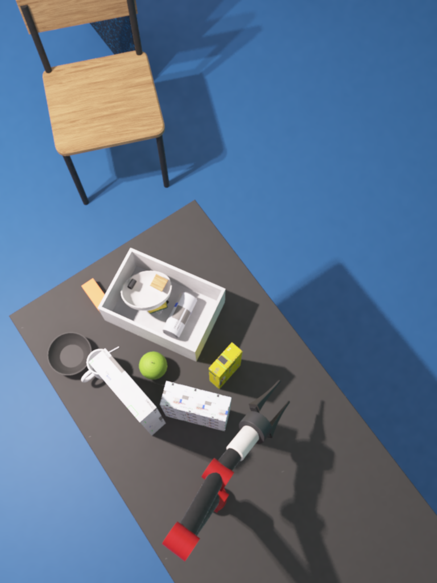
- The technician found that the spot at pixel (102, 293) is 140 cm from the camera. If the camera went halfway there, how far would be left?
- That would be 70 cm.
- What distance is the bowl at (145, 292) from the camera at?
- Depth: 139 cm.
